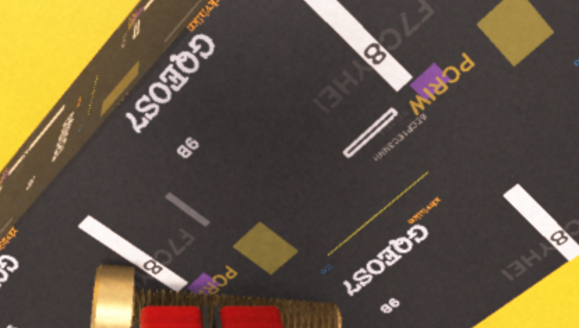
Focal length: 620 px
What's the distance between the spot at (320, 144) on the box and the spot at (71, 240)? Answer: 49 mm
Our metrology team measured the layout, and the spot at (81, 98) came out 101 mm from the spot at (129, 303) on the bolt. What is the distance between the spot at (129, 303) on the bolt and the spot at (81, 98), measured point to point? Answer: 101 mm
